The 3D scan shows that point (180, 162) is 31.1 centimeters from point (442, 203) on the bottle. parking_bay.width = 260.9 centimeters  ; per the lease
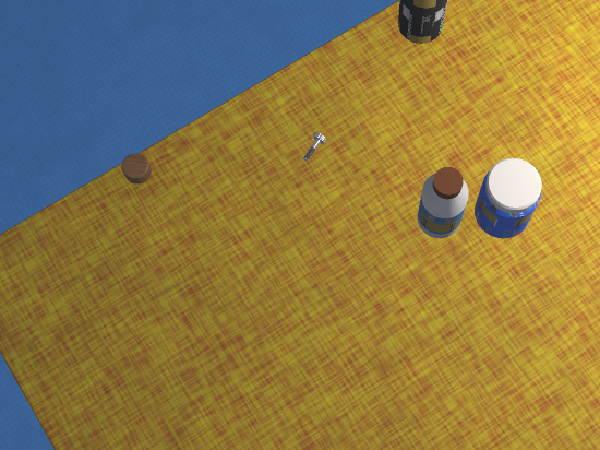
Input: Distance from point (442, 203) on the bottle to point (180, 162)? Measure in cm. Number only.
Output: 31.1
